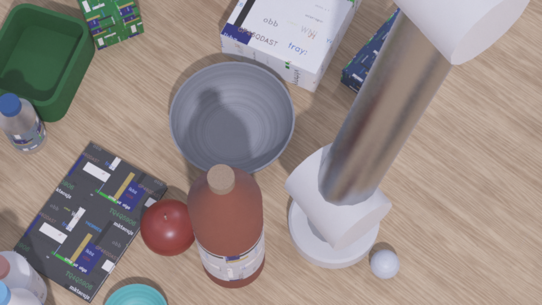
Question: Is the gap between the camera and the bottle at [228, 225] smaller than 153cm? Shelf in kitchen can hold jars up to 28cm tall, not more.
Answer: yes

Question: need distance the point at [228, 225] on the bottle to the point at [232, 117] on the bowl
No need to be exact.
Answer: around 35cm

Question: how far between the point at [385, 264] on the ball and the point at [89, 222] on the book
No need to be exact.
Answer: around 41cm

